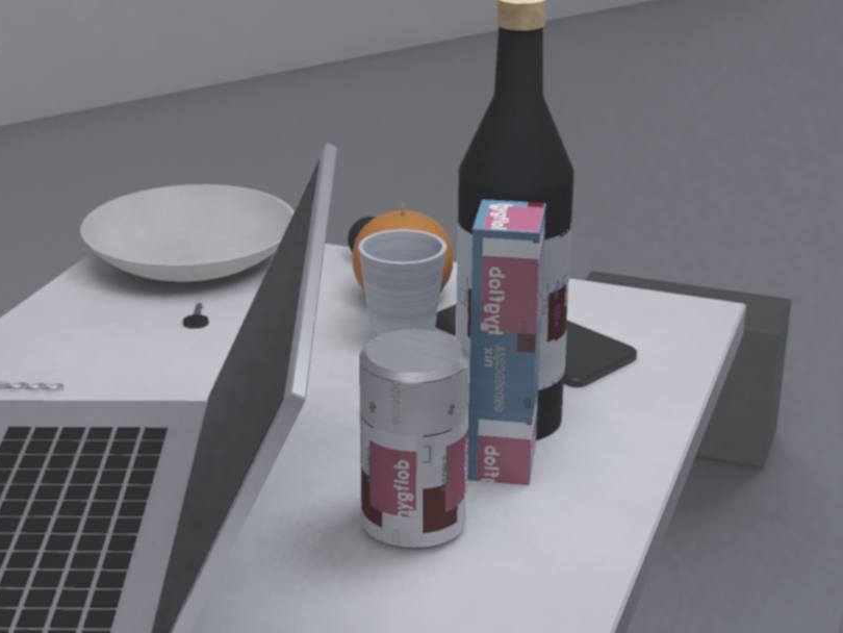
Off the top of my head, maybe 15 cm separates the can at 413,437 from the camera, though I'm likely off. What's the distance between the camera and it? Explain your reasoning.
True size ≈ 6.4 cm
Endpoints: (360, 439), (467, 439)
Apparent size = 467 - 360 = 107 px
Focal length ≈ 1550 px
Depth = focal length · true size / apparent size = 1550 · 6.4 / 107 = 92.7 cm
